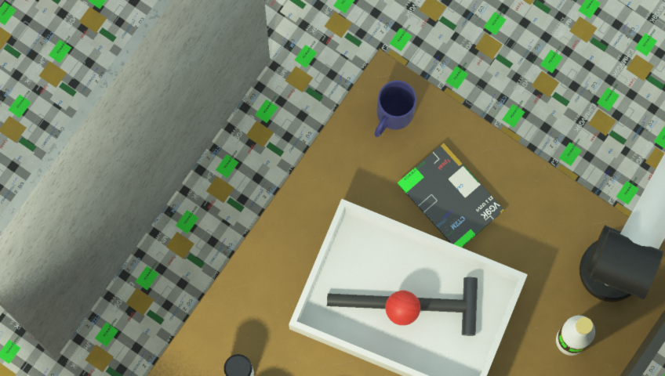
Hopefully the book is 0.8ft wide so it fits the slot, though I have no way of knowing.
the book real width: 0.4ft
